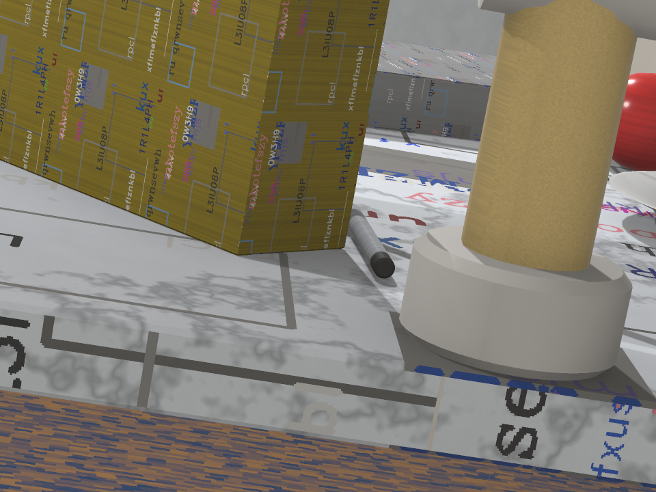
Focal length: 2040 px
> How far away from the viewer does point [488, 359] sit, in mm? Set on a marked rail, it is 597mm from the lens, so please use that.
597 millimeters
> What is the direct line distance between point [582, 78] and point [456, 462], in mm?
2127 millimeters
